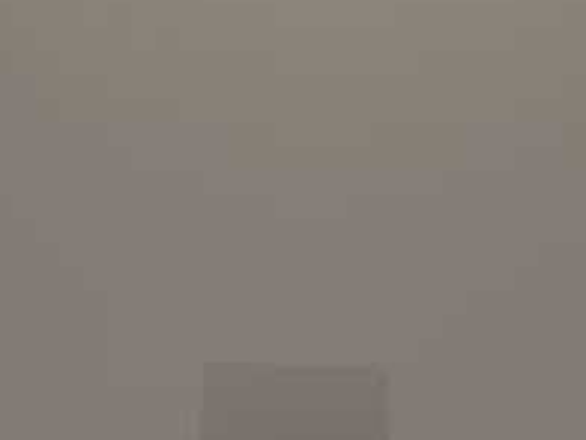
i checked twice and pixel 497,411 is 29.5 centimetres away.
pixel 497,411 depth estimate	29.5 centimetres
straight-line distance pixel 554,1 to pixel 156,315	8.7 centimetres
